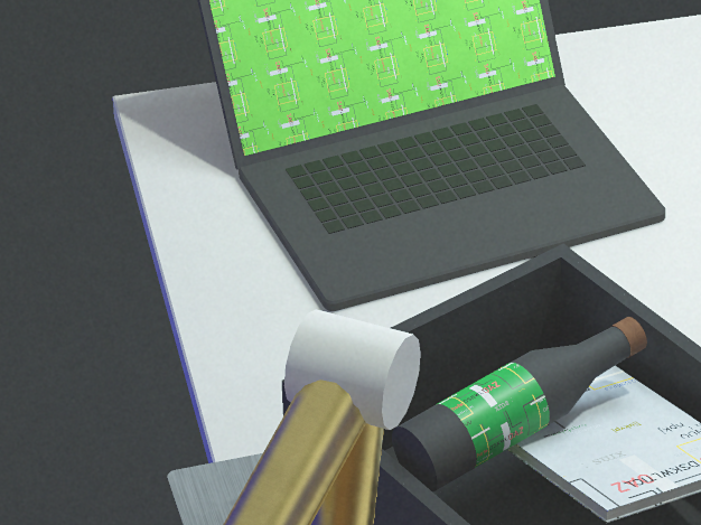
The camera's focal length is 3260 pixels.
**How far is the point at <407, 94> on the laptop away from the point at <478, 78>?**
I get 0.08 m.

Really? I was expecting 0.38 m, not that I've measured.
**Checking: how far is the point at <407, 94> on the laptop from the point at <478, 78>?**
Looks like 0.08 m.

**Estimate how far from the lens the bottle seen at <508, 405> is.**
2.62 m.

